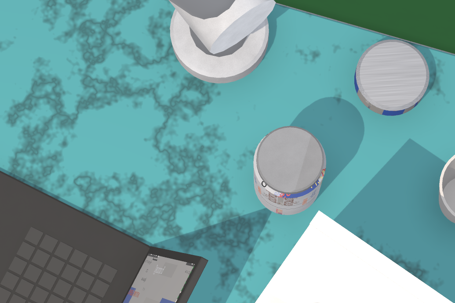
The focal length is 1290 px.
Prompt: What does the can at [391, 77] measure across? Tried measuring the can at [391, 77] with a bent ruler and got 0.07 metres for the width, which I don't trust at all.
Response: Something like 0.08 metres.

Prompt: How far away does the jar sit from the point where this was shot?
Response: About 1.34 metres from the camera.

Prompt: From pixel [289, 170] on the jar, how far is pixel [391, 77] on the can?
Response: Straight line: 0.21 metres.

